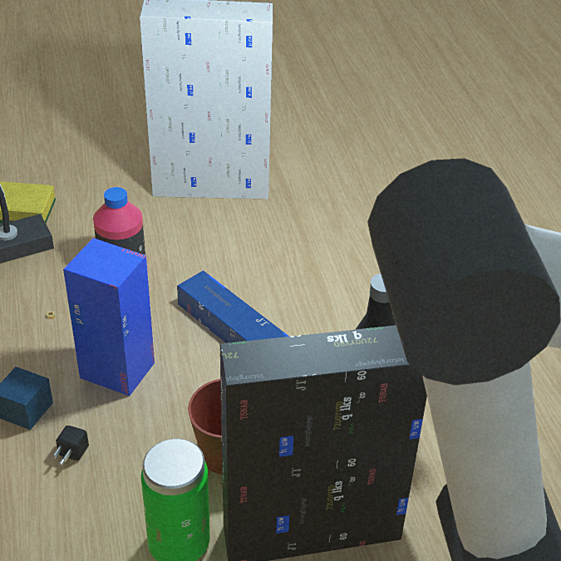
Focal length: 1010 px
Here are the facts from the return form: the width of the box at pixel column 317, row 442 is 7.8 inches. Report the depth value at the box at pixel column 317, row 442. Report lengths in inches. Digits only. 38.9
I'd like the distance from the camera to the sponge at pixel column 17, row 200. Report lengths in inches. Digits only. 58.1
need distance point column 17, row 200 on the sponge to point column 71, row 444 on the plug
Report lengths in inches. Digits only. 18.4
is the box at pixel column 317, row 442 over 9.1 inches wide no
